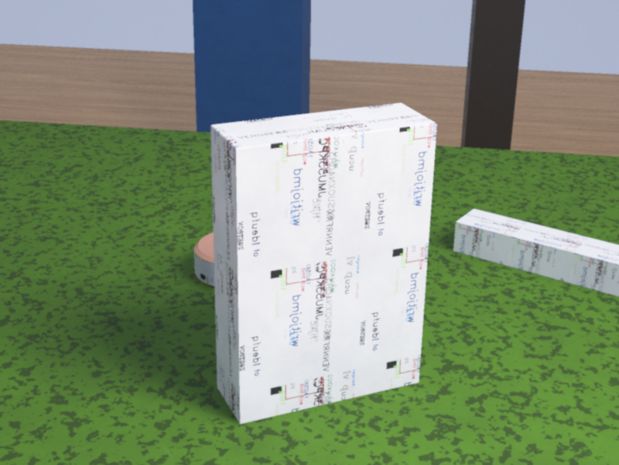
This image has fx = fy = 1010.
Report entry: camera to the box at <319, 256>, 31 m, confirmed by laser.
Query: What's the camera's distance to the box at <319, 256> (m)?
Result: Roughly 0.792 m. The 31 m figure must have the wrong number or unit.
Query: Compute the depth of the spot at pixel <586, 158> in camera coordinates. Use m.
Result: 1.422 m
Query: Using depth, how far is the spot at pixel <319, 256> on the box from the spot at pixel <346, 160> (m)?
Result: 0.08 m
